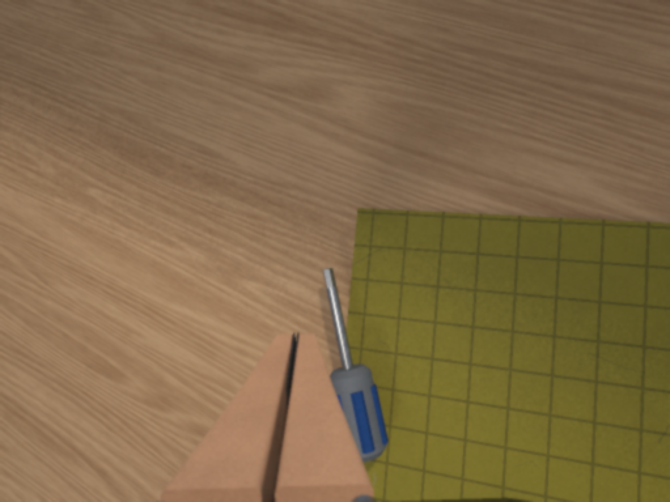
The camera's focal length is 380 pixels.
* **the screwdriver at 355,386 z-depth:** 182 millimetres
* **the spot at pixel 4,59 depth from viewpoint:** 293 millimetres
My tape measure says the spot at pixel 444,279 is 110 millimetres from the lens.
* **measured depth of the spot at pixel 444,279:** 110 millimetres
